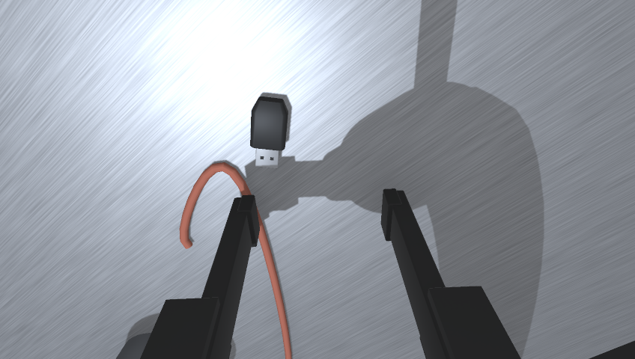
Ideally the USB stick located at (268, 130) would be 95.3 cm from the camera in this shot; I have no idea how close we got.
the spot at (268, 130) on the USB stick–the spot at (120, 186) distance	9.6 cm.
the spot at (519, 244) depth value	22.7 cm.
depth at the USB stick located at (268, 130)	17.2 cm.
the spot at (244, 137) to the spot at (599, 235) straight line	23.2 cm.
